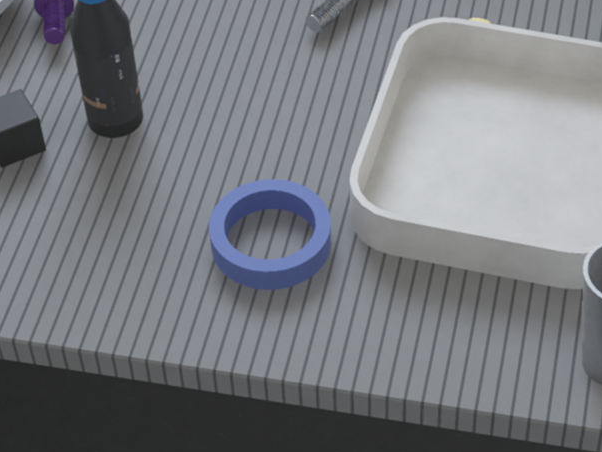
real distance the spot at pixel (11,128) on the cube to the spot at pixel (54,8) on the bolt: 0.17 metres
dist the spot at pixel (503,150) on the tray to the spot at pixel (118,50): 0.34 metres
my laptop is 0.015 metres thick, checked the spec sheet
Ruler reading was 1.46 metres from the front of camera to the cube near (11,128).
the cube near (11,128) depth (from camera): 1.46 metres
